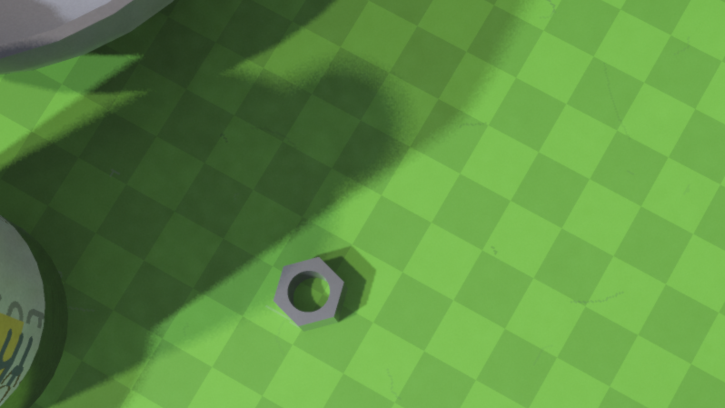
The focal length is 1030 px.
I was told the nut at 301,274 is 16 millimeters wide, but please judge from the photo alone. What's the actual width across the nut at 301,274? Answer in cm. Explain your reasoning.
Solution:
Distance from the camera ≈ 26.2 cm
Opposite edges: (283, 266), (338, 321)
Span in the image = sqrt((338 - 283)^2 + (321 - 266)^2) = 78 px
True span = distance from the camera * span in the image / focal length = 26.2 * 78 / 1030 = 2.0 cm
